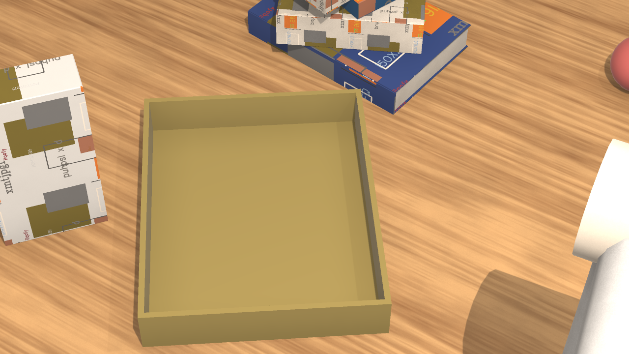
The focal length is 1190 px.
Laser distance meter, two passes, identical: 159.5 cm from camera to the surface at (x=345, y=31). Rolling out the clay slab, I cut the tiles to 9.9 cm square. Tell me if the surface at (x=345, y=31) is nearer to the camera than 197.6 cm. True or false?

True

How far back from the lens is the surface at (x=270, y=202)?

148.2 cm

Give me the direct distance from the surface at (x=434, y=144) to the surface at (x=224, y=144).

27.4 cm

